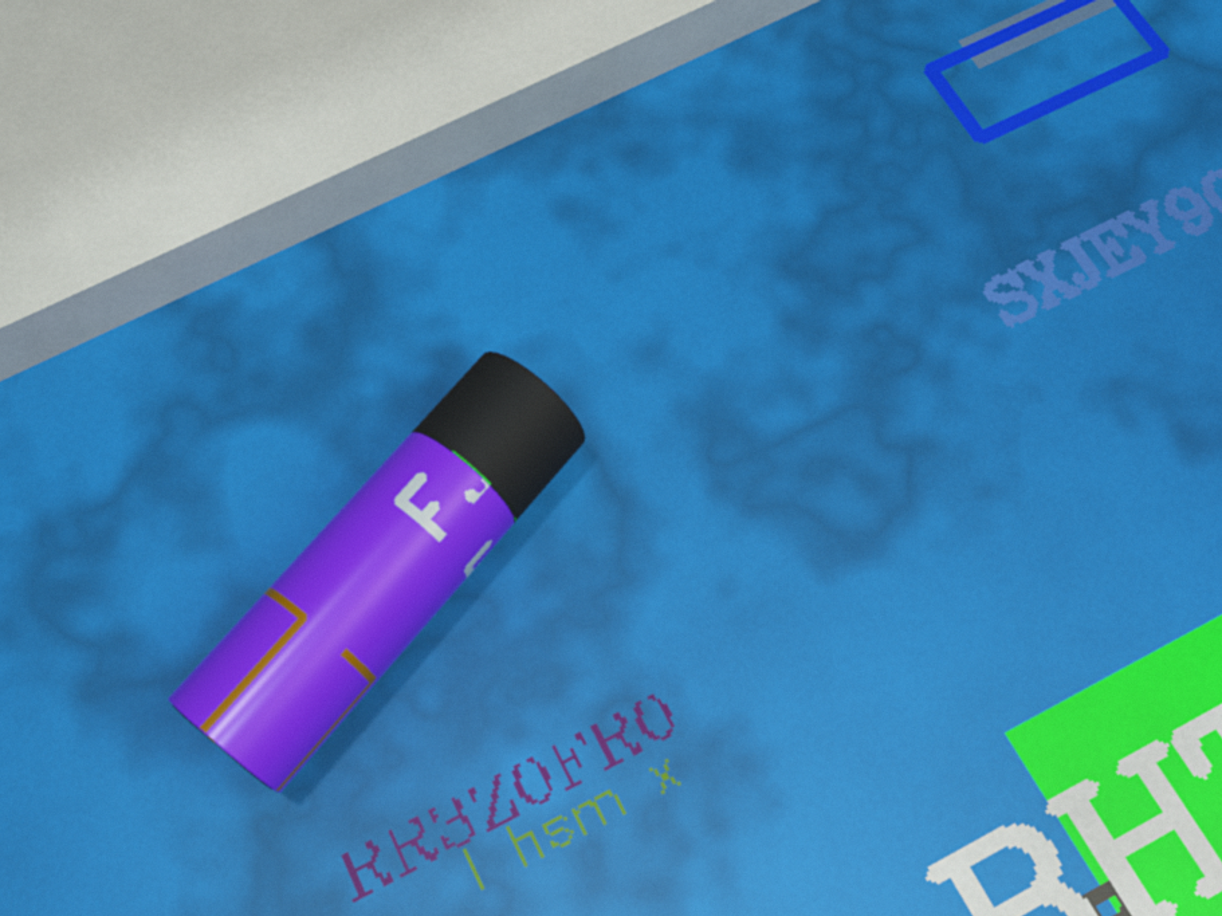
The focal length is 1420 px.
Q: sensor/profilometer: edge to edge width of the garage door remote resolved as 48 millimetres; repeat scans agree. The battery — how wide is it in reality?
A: 20 millimetres.
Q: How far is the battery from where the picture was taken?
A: 202 millimetres.
